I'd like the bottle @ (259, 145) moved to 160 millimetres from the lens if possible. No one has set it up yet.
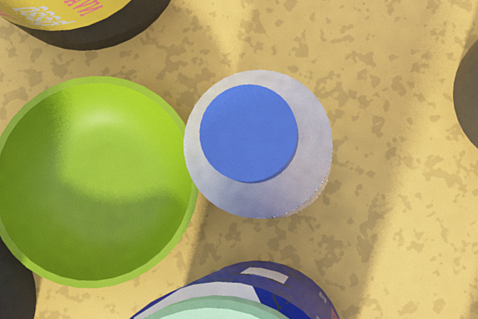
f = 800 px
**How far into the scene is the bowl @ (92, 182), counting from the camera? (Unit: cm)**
35.1 centimetres.

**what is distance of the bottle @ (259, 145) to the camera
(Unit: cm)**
24.5 centimetres.

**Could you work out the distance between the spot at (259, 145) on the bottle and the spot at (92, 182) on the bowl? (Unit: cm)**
13.6 centimetres.

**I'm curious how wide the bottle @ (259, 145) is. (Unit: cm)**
5.1 centimetres.

